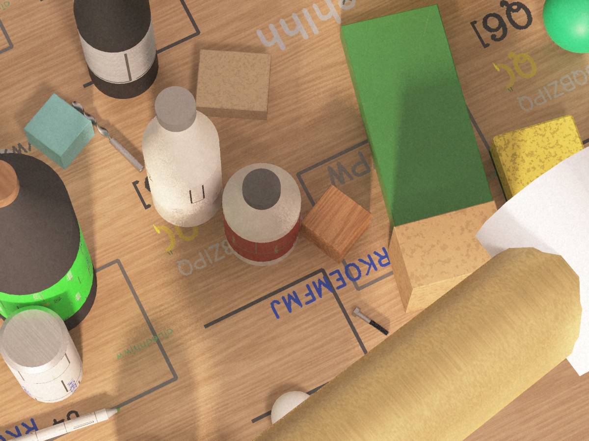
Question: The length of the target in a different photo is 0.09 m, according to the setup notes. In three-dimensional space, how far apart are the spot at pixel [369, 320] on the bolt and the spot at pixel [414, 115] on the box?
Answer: 0.18 m

